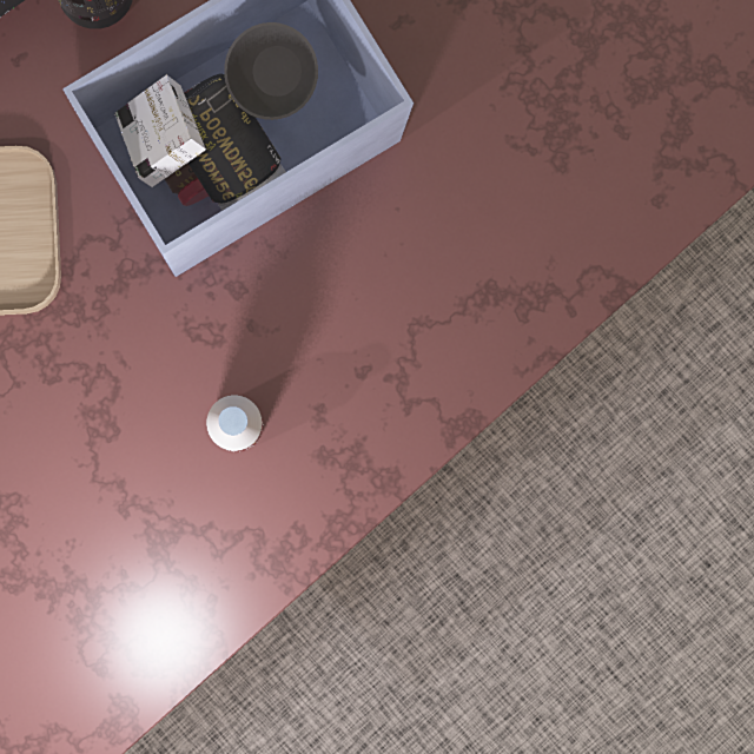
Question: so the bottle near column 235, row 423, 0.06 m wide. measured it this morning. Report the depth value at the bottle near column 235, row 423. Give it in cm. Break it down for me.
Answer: Physical span = 6.0 cm (given)
Edges: (207, 423), (262, 423)
Apparent span = 262 - 207 = 55 px
Focal length ≈ 1870 px
Distance from the camera = focal length · physical span / apparent span = 1870 · 6.0 / 55 = 204.0 cm
